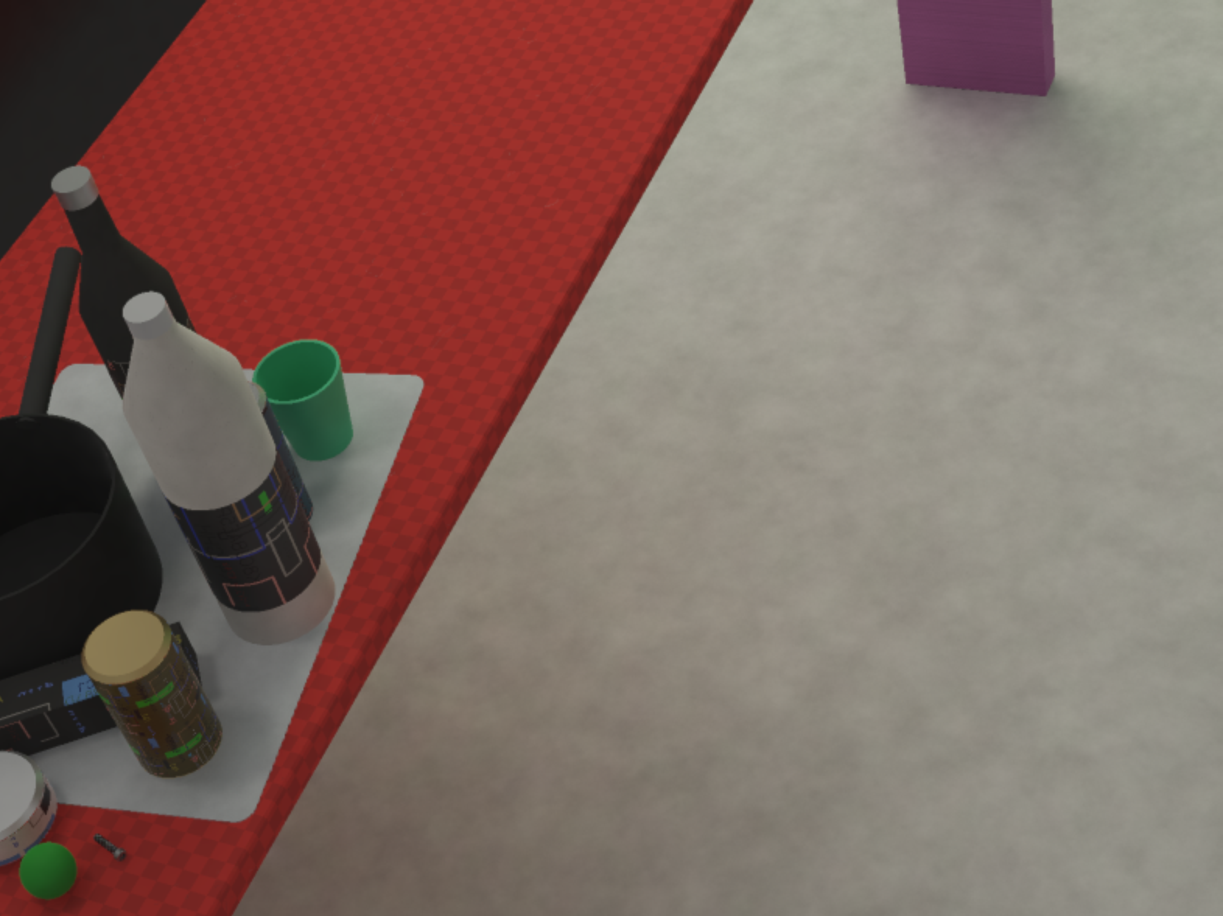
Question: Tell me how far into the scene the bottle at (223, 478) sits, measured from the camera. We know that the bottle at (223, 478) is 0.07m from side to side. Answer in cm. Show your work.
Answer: Real size ≈ 7.0 cm, as given
Endpoints: (163, 493), (271, 439)
Apparent size = √((271 − 163)² + (493 − 439)²) = 121 px
Focal length ≈ 2200 px
Distance = focal length × real size ÷ apparent size = 2200 × 7.0 ÷ 121 = 127.3 cm
